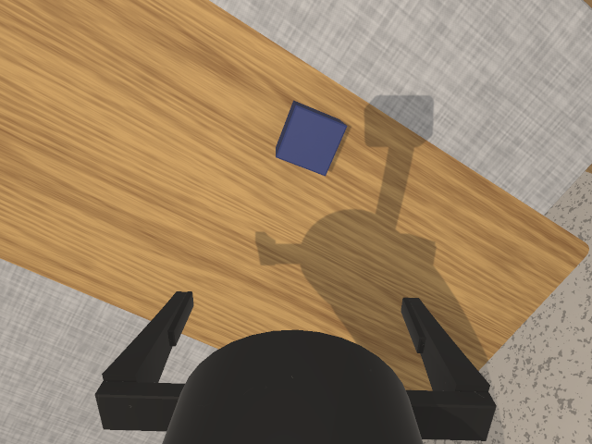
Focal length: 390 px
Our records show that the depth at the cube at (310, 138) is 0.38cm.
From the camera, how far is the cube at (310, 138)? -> 0.38cm can't be right. It looks like about 23.7cm.
